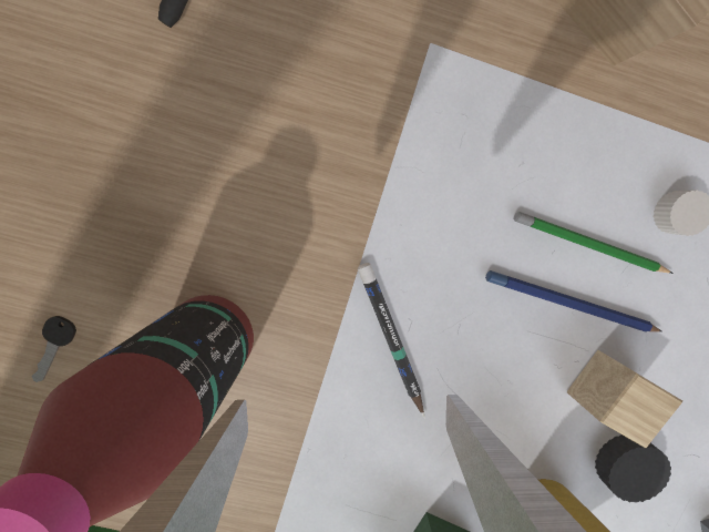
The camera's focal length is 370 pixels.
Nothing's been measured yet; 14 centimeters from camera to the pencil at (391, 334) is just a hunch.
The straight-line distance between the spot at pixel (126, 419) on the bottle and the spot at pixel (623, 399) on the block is 28 centimeters.
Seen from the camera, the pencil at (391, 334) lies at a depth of 26 centimeters.
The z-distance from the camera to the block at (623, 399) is 24 centimeters.
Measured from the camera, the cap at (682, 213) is 25 centimeters away.
